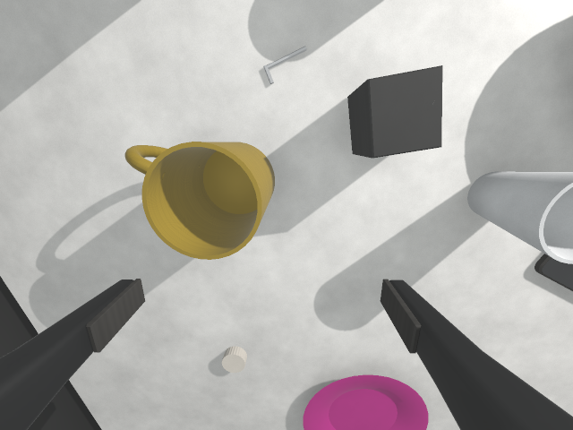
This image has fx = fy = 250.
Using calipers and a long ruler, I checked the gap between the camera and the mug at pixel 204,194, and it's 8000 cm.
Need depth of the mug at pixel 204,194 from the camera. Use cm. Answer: About 26 cm, going by the photo. Is 8000 cm a typo?
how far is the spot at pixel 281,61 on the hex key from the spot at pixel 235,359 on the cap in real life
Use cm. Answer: about 35 cm
